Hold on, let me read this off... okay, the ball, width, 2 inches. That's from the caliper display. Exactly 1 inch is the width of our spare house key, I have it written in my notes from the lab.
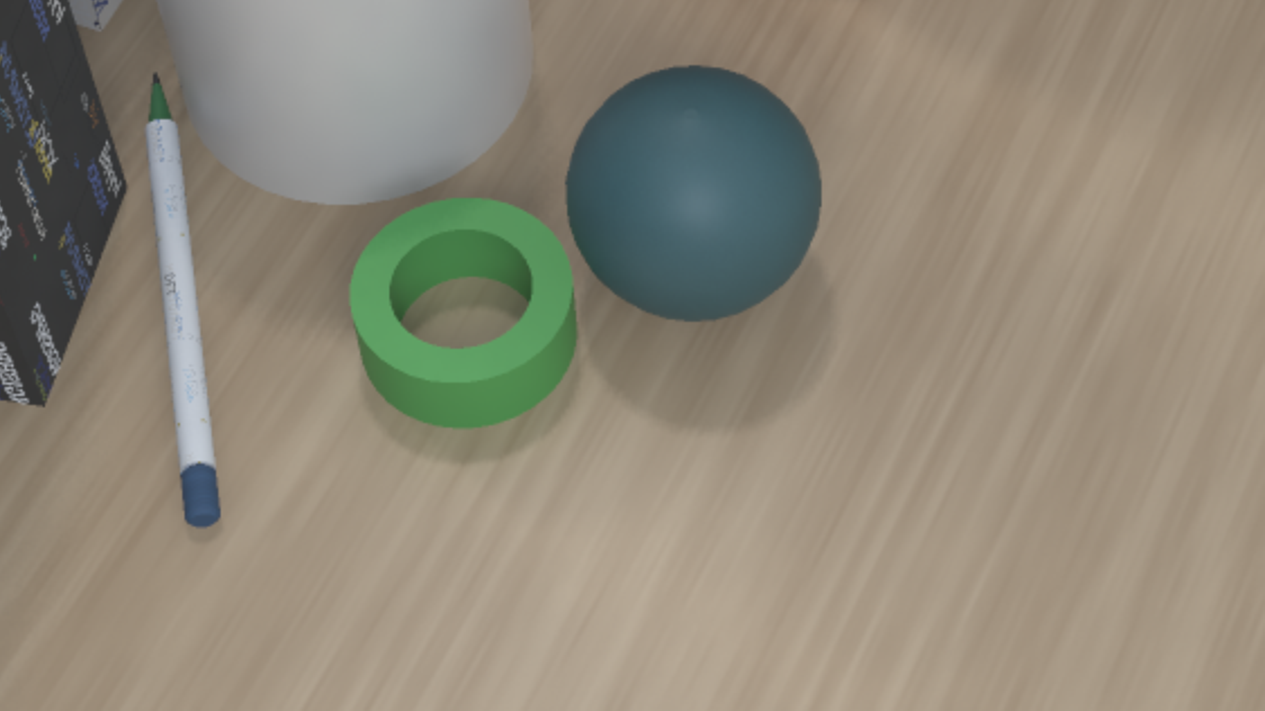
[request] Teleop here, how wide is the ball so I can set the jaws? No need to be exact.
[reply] 2 inches
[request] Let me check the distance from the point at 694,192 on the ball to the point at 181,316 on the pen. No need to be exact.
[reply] around 5 inches
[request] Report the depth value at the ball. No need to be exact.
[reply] around 20 inches
